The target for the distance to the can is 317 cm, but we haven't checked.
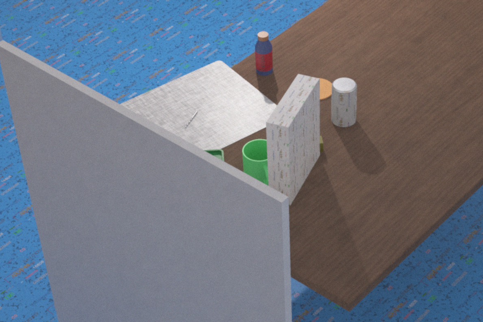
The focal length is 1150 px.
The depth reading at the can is 299 cm.
